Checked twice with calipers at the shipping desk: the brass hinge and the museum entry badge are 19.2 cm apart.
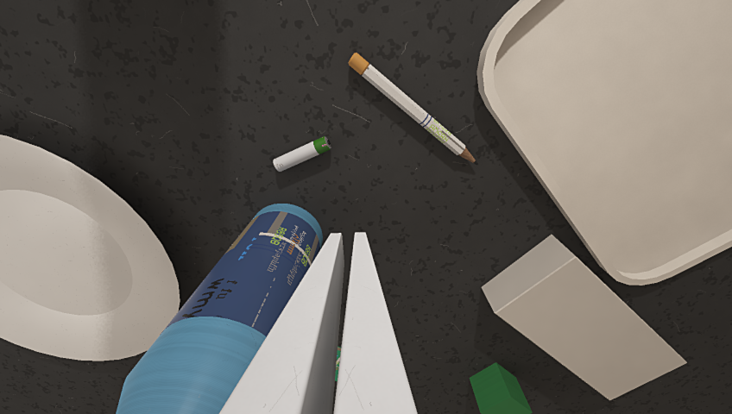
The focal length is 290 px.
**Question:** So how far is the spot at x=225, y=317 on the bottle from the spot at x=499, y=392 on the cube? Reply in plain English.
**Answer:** roughly 29.7 cm

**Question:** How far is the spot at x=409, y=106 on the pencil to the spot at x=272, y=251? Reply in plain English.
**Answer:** 13.3 cm

